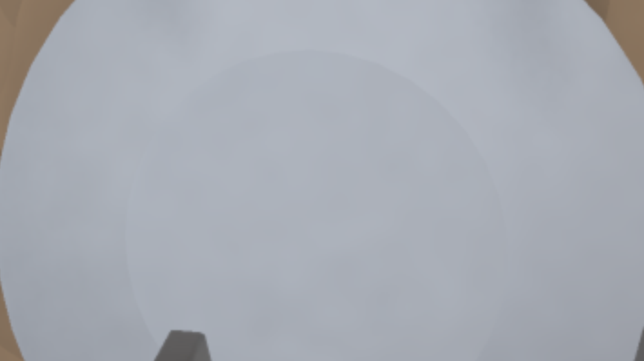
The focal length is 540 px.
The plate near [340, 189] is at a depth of 0.16 metres.
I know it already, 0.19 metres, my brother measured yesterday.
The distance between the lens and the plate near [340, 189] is 0.19 metres.
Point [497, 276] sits 0.178 metres from the camera.
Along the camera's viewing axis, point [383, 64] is 0.185 metres out.
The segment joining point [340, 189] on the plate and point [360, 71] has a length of 0.042 metres.
